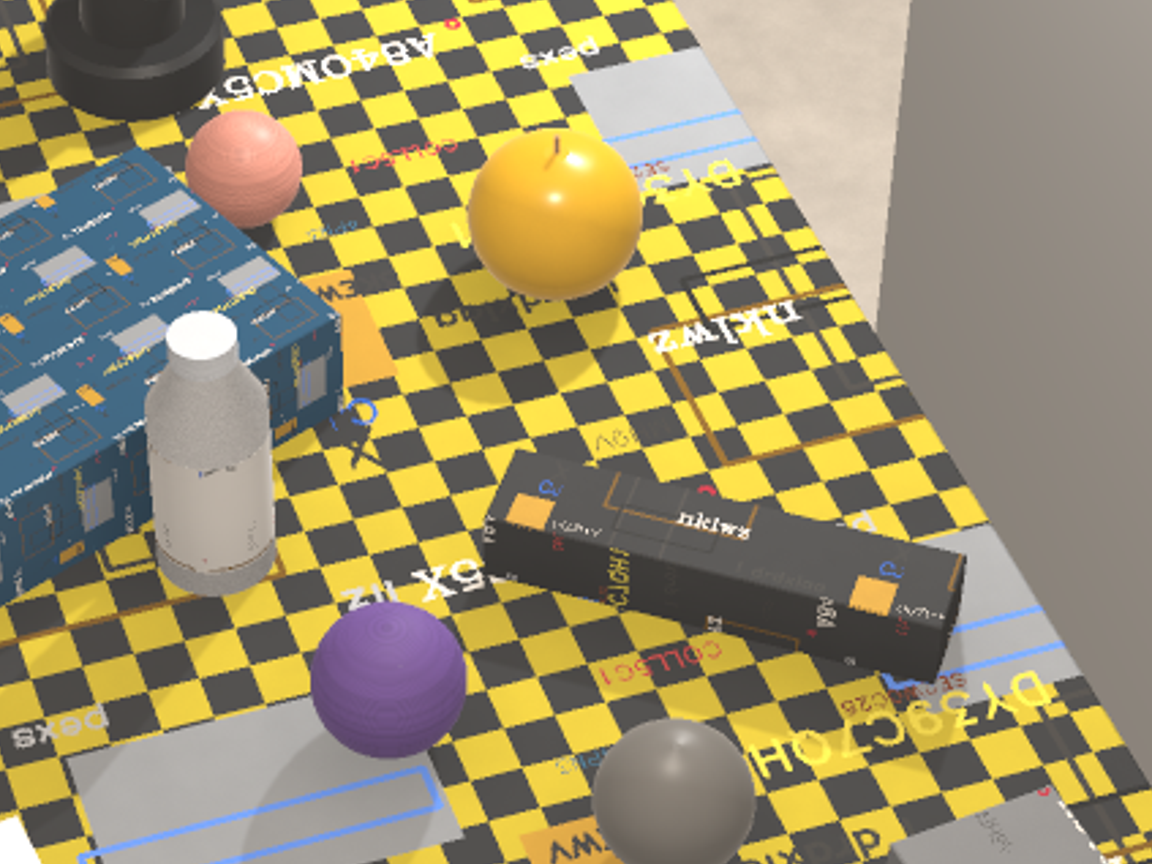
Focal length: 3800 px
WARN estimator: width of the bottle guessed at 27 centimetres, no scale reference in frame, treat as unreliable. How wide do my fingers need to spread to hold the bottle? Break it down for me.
Depth ≈ 163.7 cm
Endpoints: (150, 457), (270, 449)
Apparent span = √((270 - 150)² + (457 - 449)²) = 120 px
Actual span = depth × apparent span / focal length = 163.7 × 120 / 3800 = 5.2 cm
